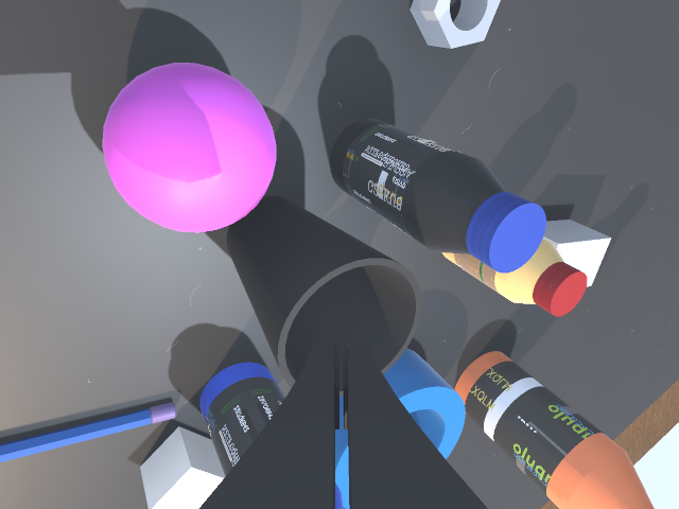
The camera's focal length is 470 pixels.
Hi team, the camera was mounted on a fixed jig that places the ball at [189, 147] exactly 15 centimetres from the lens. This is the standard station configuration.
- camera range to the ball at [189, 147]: 15 centimetres
